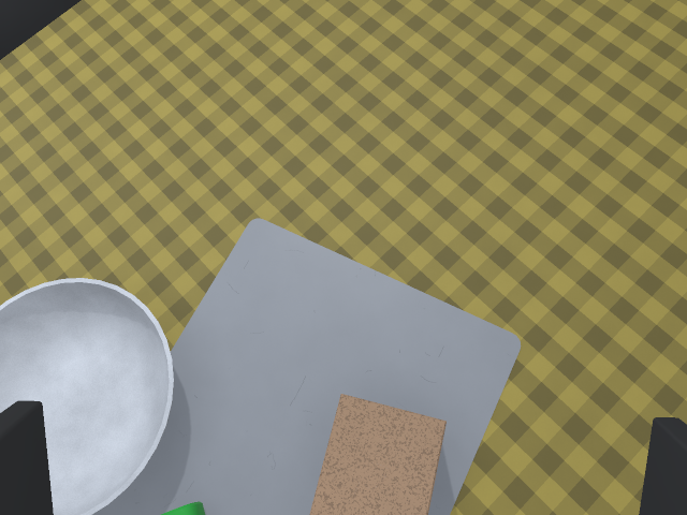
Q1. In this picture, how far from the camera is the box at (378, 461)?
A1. 292 mm

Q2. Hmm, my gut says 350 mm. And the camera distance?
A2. 292 mm

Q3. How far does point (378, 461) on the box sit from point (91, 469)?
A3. 201 mm

